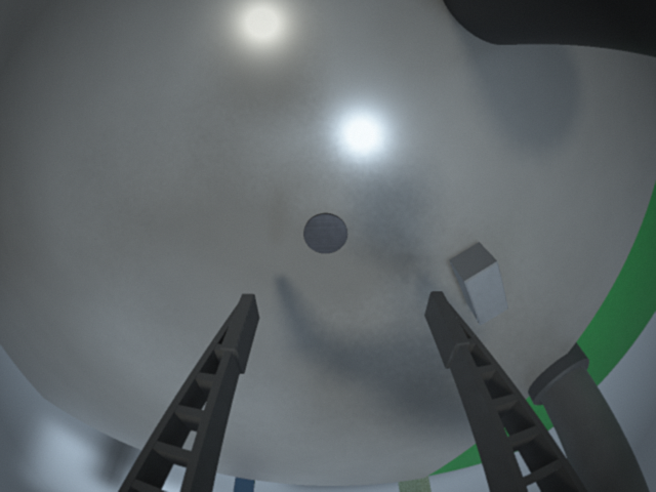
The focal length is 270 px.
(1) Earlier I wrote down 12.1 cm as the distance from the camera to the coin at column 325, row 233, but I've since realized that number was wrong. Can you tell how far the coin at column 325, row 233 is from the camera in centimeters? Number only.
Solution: 12.9
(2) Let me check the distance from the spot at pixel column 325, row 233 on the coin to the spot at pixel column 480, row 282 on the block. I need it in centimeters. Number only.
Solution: 8.2
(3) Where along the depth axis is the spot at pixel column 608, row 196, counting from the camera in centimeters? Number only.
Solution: 11.8
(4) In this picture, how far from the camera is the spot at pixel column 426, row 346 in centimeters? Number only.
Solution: 17.4
